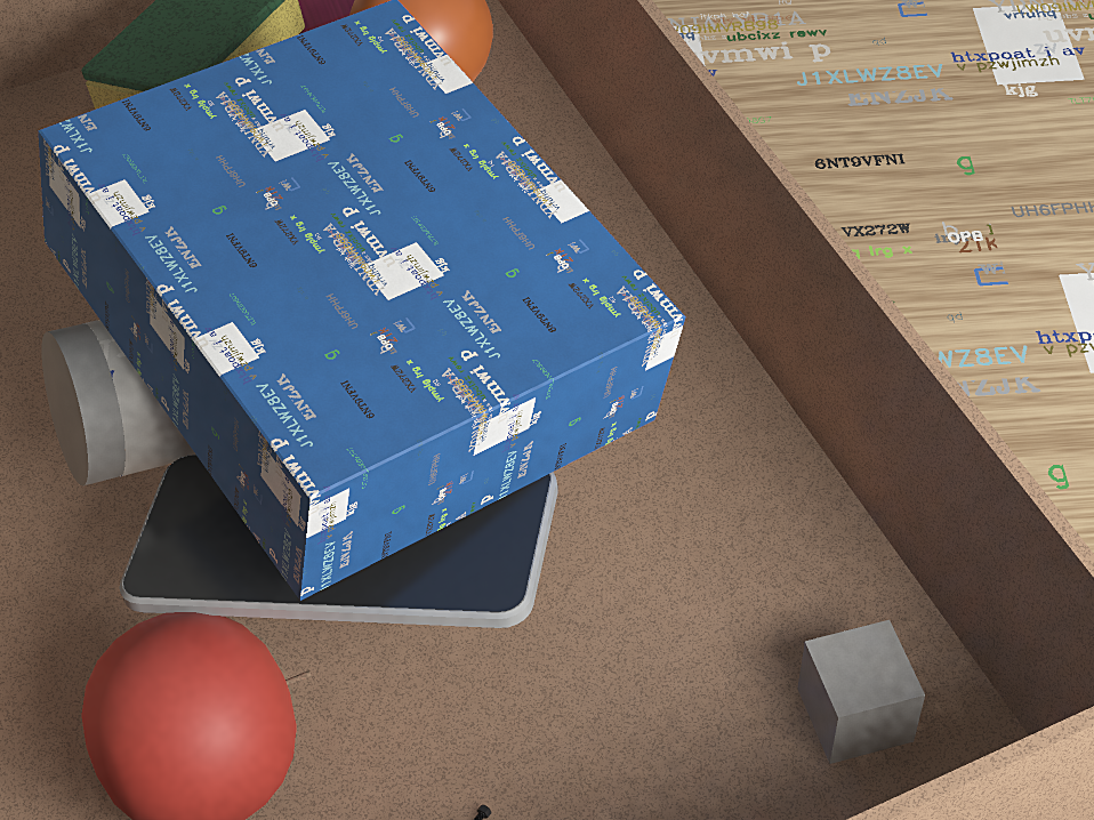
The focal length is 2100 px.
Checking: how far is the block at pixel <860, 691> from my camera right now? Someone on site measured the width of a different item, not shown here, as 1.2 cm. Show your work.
True span ≈ 4.6 cm
Opposite edges: (805, 705), (915, 676)
Span in pixels = √((915 - 805)² + (705 - 676)²) = 114 px
Distance from the camera = focal length × true span / span in pixels = 2100 × 4.6 / 114 = 84.7 cm
